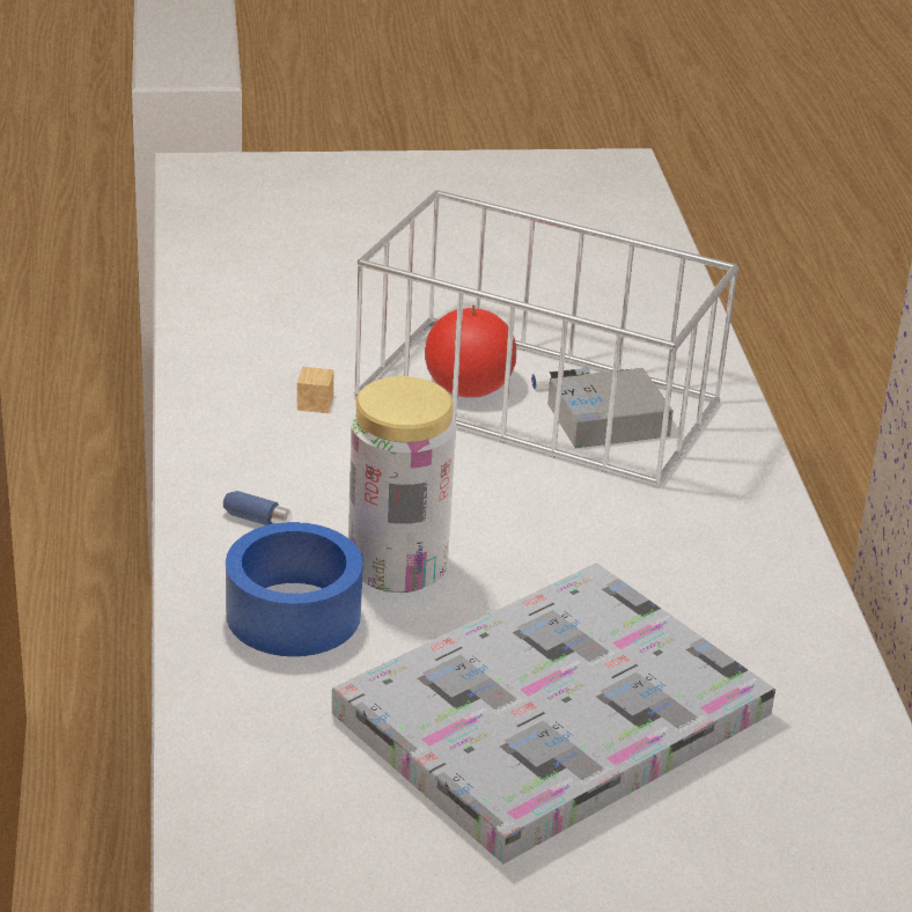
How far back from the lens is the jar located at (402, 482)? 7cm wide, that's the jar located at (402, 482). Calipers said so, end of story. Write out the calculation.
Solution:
Actual span = 7.0 cm (your figure)
Opposite edges: (350, 482), (452, 485)
Span in pixels = √((452 − 350)² + (485 − 482)²) = 102 px
Focal length ≈ 2100 px
Depth = focal length × actual span ÷ span in pixels = 2100 × 7.0 ÷ 102 = 144.1 cm
